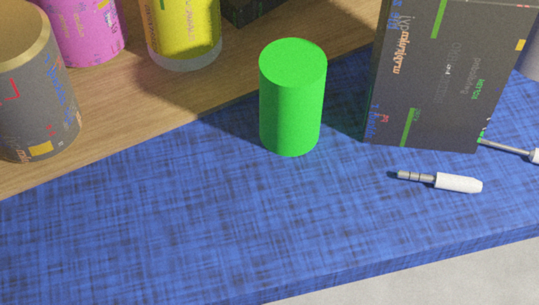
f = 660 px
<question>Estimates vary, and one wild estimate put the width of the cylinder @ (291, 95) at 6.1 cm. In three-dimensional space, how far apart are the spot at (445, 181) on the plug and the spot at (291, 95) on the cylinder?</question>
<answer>Straight line: 14 cm.</answer>
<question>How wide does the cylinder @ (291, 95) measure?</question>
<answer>About 4.7 cm across.</answer>
